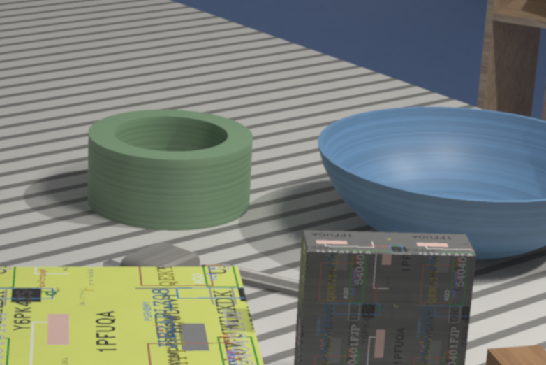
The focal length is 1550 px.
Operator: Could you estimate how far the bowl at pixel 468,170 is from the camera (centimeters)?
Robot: ~107.8cm
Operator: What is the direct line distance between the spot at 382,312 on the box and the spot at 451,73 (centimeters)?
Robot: ~386.1cm
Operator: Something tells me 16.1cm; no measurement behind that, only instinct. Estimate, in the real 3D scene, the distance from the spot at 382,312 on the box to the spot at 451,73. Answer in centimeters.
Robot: ~386.1cm
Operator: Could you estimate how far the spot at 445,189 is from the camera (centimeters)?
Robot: ~107cm
